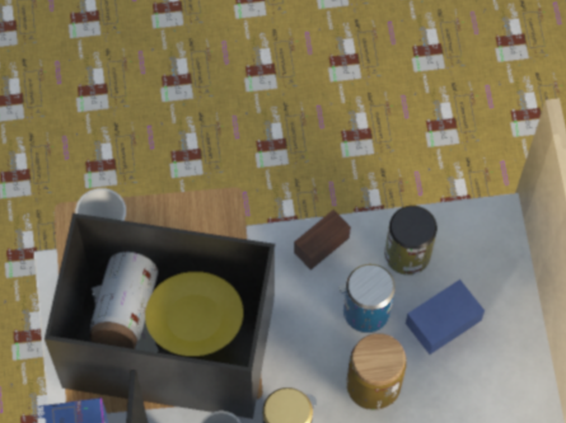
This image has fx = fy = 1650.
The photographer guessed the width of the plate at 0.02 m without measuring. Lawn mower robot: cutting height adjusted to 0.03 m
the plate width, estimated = 0.14 m
